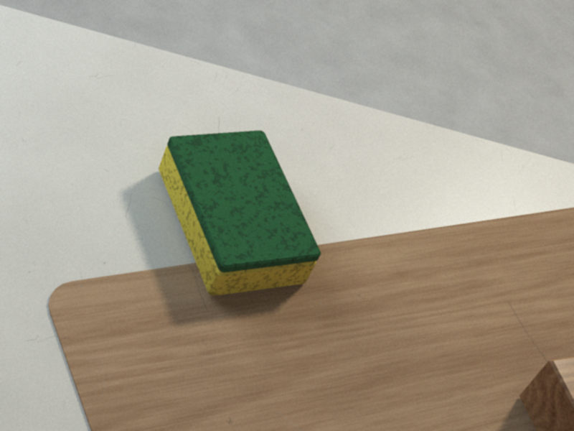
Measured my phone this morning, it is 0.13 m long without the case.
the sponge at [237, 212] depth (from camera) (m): 0.639
